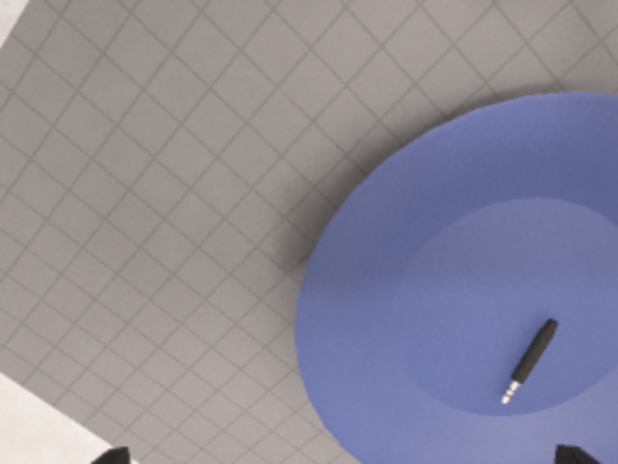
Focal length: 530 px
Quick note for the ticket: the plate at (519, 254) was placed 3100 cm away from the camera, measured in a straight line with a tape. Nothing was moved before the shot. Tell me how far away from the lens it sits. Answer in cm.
About 22.7 cm, going by the photo. Is 3100 cm a typo?
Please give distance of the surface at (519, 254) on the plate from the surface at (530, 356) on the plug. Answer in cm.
4.9 cm
